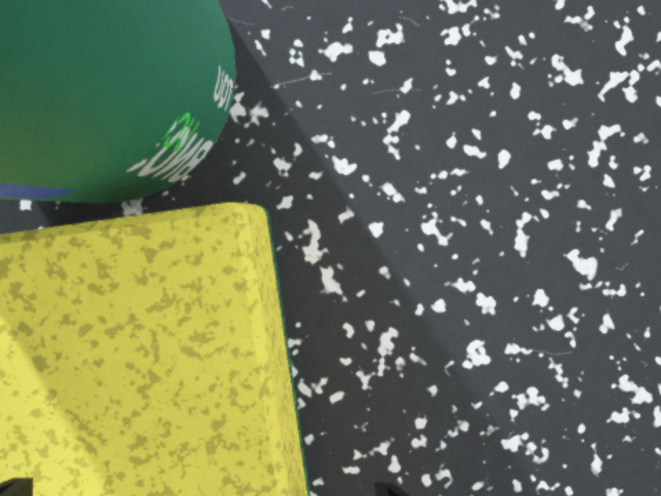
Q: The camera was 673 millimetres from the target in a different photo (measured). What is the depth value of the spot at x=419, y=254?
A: I'd say 156 millimetres.
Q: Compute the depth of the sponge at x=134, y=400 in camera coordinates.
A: I'd say 117 millimetres.
